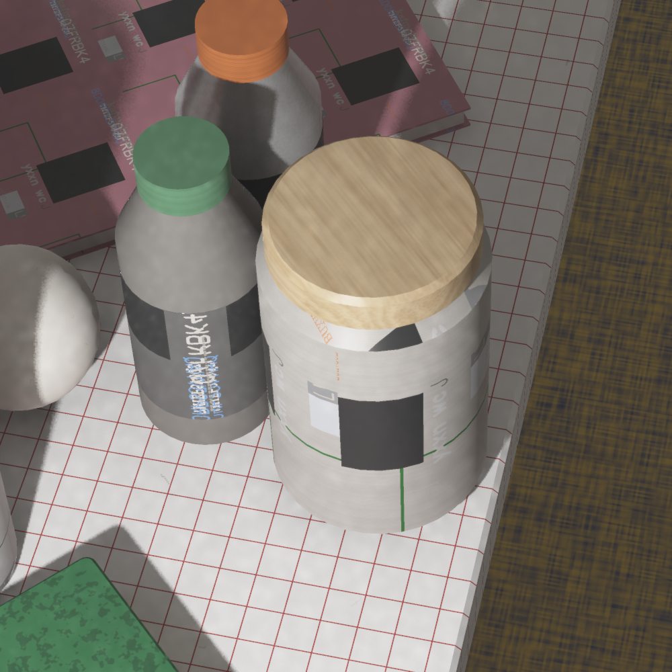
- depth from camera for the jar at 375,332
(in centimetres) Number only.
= 76.8
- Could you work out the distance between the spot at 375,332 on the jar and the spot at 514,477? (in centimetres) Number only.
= 95.4
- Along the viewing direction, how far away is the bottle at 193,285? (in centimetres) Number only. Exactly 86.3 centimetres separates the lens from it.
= 86.3
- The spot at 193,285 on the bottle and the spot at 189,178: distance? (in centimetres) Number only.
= 4.1
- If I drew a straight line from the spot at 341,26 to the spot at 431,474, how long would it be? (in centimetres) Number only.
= 24
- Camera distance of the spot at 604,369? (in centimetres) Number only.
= 187.6
